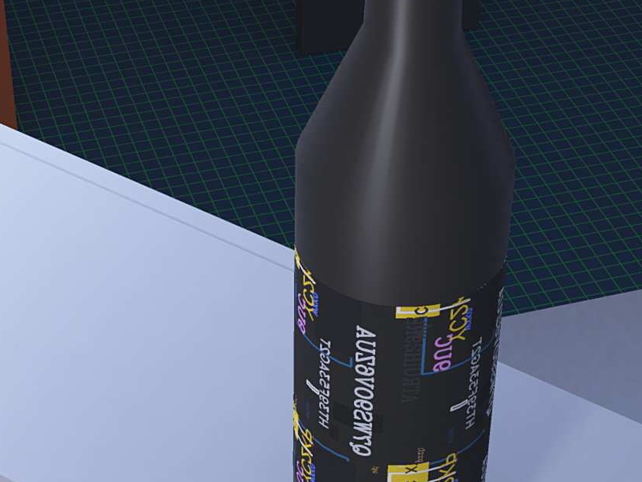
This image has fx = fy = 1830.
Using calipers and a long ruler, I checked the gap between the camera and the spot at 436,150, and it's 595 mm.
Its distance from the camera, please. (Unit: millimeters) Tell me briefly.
595 mm.
